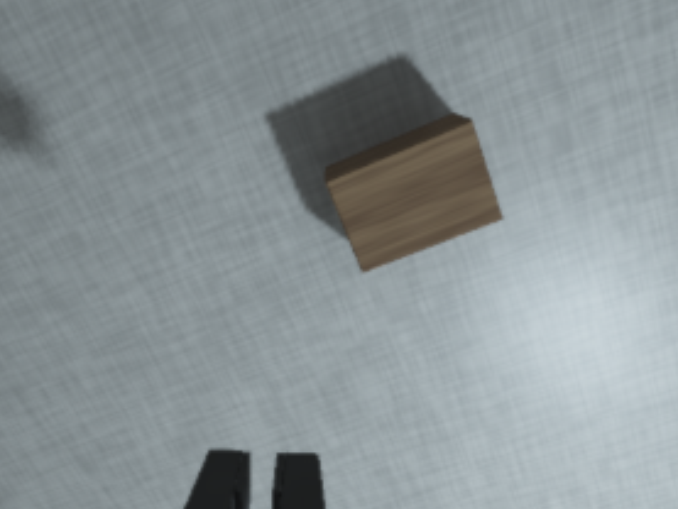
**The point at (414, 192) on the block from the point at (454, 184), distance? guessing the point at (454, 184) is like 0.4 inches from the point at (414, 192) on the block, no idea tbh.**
I get 0.6 inches.

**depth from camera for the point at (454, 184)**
Its depth is about 9.2 inches.

